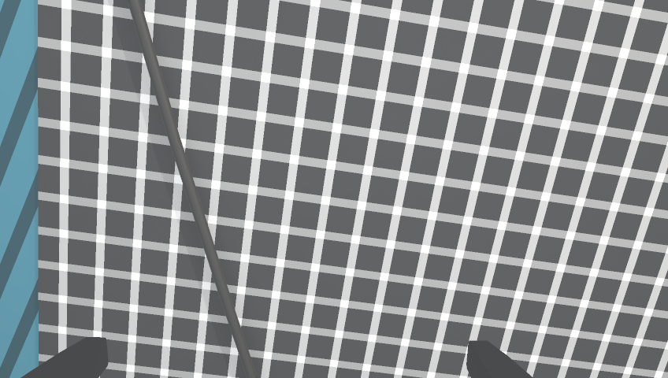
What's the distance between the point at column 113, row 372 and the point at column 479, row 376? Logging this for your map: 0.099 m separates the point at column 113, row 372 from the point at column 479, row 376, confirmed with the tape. 0.099 m, as you mentioned.
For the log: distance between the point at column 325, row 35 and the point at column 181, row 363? 0.096 m
